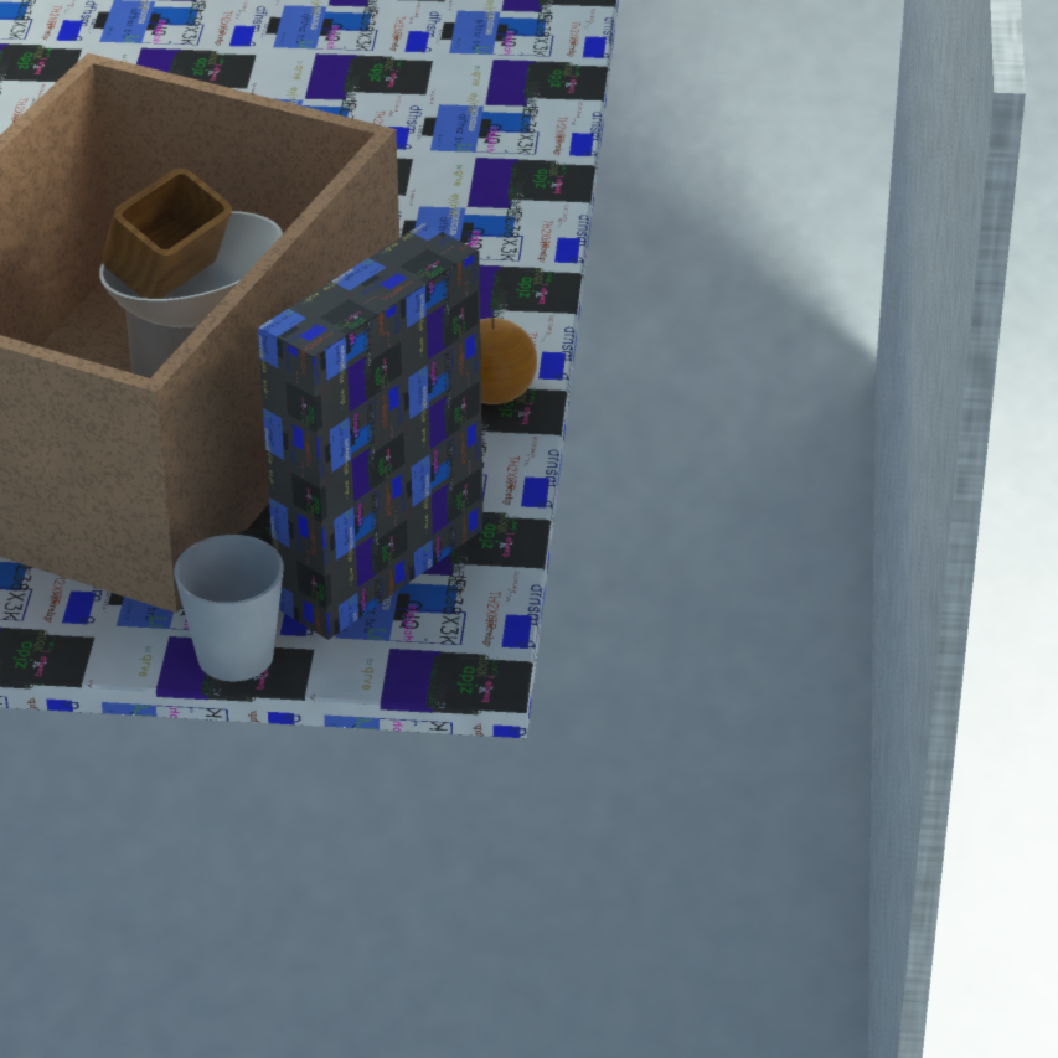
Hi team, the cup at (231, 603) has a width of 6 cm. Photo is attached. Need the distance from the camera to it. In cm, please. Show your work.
Physical size ≈ 6.0 cm (given)
Edges: (187, 619), (279, 594)
Size in the image = √((279 − 187)² + (619 − 594)²) = 95 px
Focal length ≈ 3370 px
Depth = focal length × physical size / size in the image = 3370 × 6.0 / 95 = 212.8 cm
